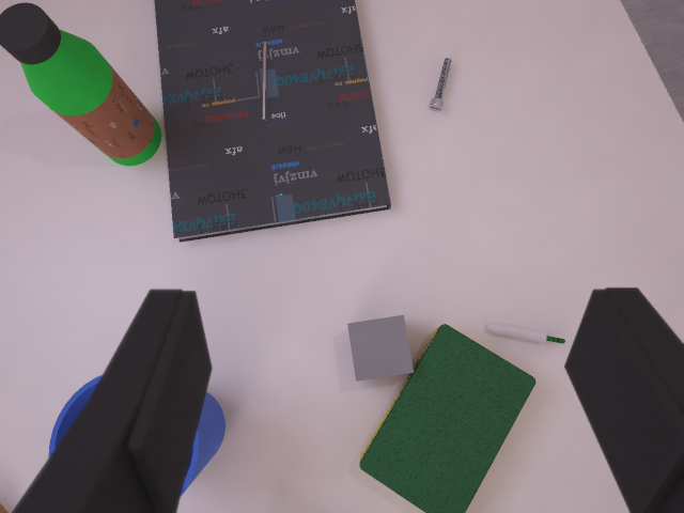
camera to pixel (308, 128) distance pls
~40.9 cm
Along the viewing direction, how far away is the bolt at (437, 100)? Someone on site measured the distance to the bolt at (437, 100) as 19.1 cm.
19.1 cm
